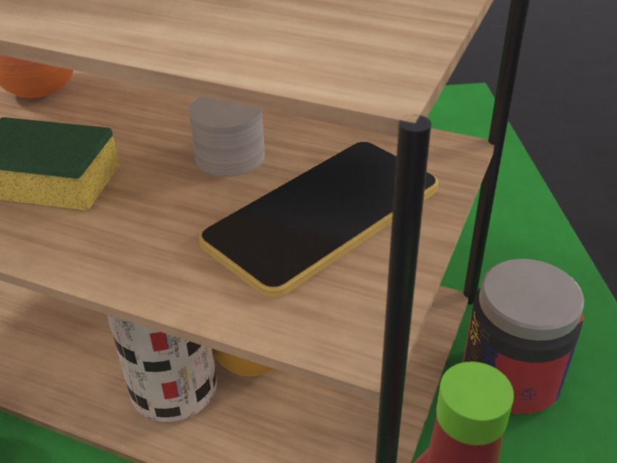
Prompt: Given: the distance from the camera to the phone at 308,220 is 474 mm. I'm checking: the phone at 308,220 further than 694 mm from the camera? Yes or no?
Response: No

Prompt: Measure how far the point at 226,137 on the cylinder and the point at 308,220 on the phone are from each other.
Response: Straight line: 87 mm.

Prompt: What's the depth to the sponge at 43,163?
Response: That's 485 mm.

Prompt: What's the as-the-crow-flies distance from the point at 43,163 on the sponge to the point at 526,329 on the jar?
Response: Straight line: 346 mm.

